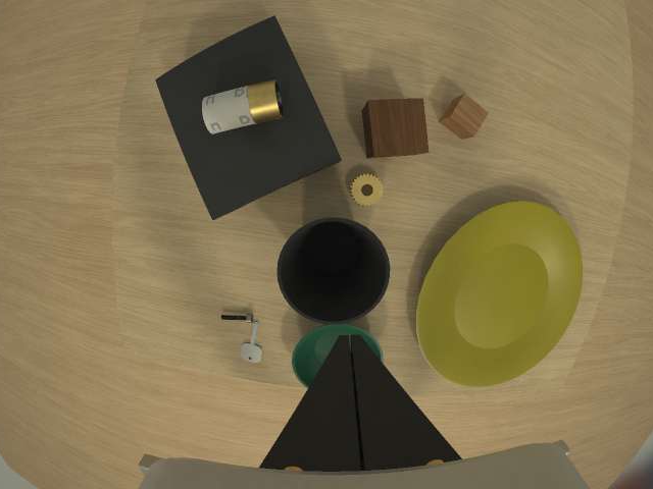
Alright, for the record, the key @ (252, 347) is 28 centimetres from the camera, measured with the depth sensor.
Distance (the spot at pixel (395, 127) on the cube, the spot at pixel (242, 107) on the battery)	10.2 centimetres.
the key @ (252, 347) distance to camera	28 centimetres.
